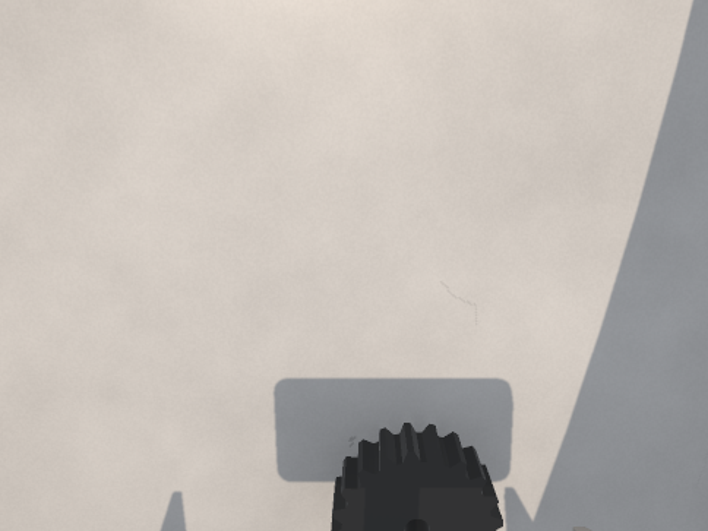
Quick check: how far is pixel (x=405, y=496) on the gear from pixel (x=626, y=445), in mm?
Roughly 71 mm
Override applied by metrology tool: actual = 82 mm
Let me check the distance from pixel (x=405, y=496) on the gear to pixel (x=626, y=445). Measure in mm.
82 mm
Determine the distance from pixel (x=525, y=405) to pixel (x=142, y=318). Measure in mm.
Roughly 132 mm
